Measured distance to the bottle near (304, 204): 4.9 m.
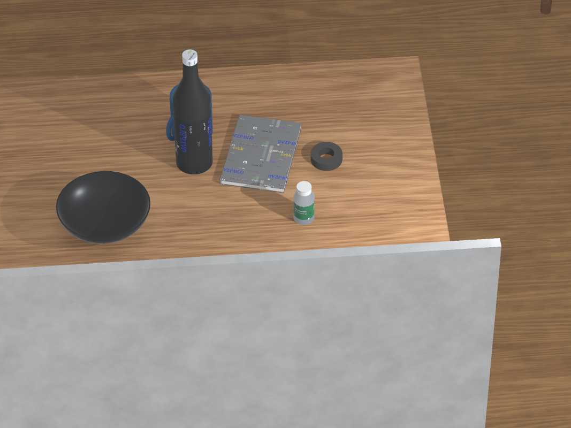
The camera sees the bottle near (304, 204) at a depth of 4.9 m.
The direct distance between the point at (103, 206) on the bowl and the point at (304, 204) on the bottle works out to 0.4 m.
